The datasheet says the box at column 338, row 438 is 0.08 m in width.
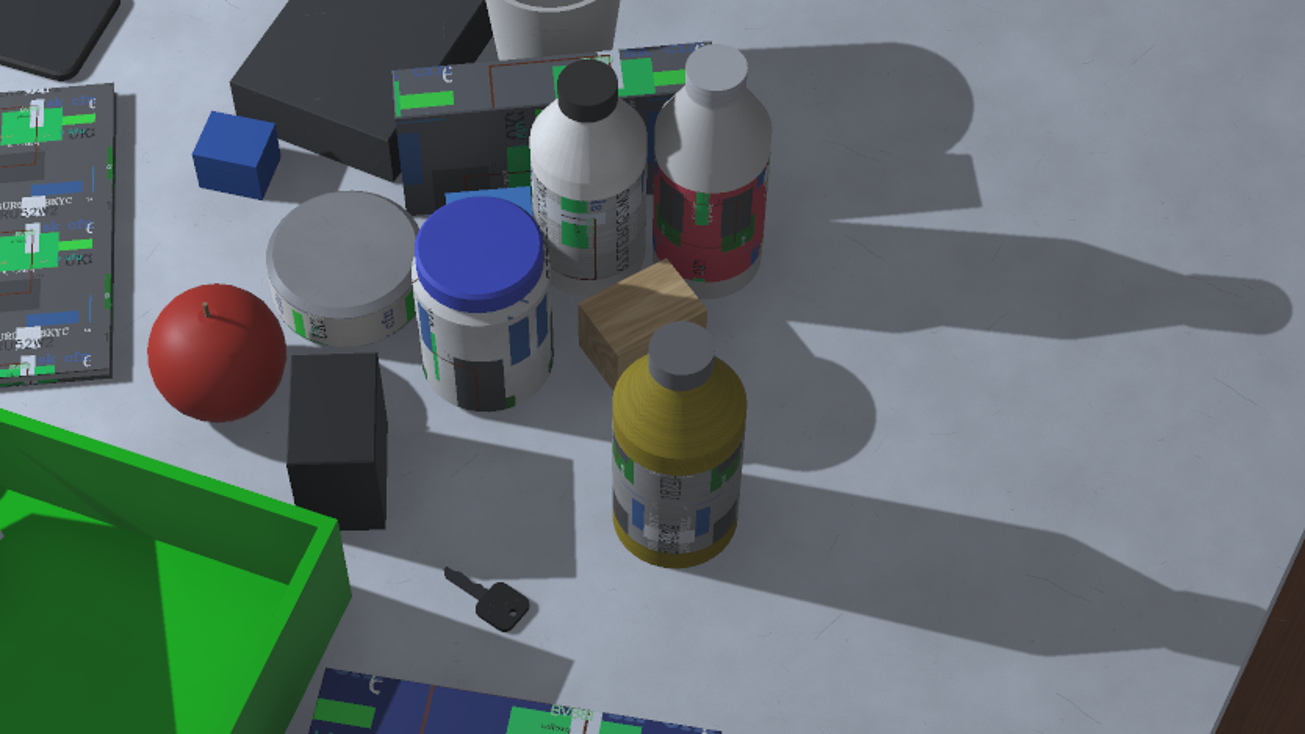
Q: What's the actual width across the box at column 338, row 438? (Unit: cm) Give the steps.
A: Actual span ≈ 8.0 cm (your figure)
There's nothing to calculate: the width is 8.0 cm.
